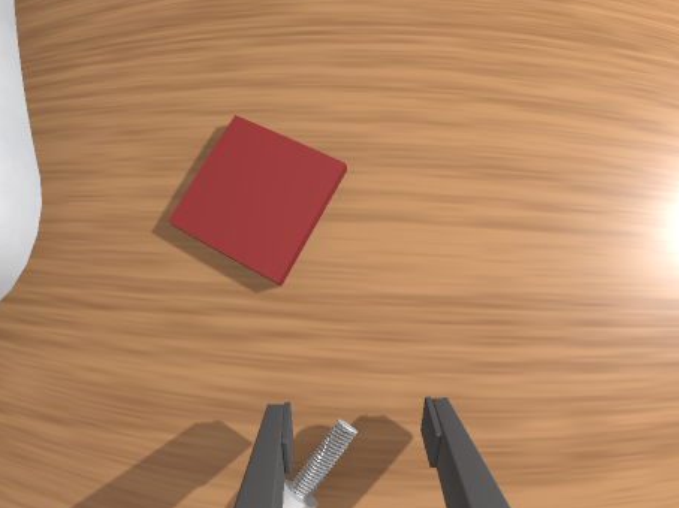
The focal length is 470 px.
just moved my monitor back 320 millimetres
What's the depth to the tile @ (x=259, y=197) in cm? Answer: 16.5 centimeters, roughly.
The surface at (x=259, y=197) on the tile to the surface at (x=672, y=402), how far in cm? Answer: I'd say 17.4 centimeters.
